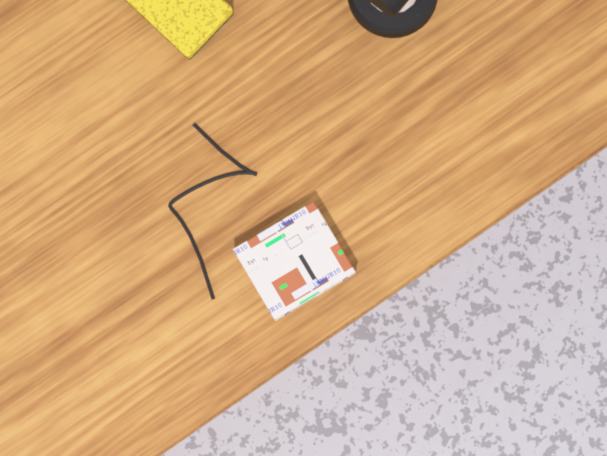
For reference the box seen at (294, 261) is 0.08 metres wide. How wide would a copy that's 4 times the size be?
0.32 metres
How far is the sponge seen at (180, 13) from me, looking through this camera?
about 2.51 metres
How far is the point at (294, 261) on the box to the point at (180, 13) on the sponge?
about 0.24 metres
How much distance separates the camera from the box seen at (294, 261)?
about 2.48 metres
